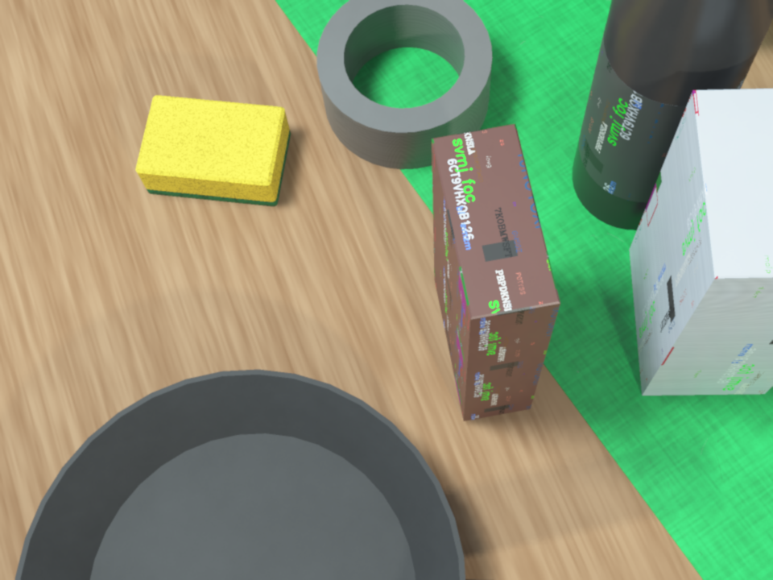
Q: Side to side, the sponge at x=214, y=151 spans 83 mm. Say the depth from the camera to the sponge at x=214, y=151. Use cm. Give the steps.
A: True span ≈ 8.3 cm, as given
Edge pixels: (208, 199), (218, 101)
Apparent span = √((218 − 208)² + (199 − 101)²) = 99 px
Focal length ≈ 1090 px
Depth = focal length × true span / apparent span = 1090 × 8.3 / 99 = 91.4 cm
